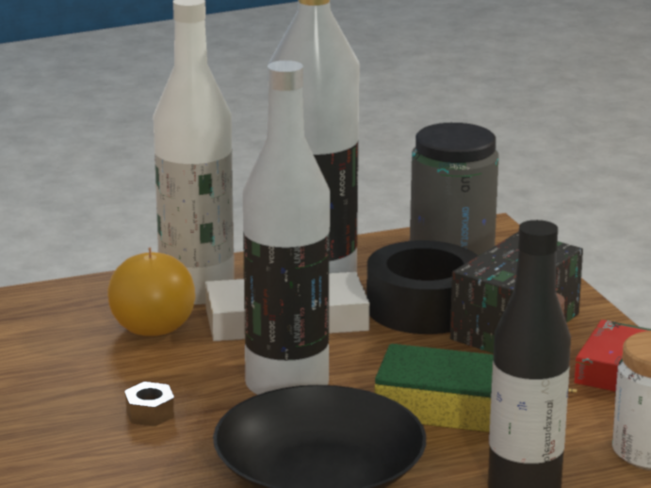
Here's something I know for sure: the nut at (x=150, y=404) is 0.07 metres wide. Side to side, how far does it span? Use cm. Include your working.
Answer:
True size ≈ 7.0 cm (your figure)
So the width is 7.0 cm.
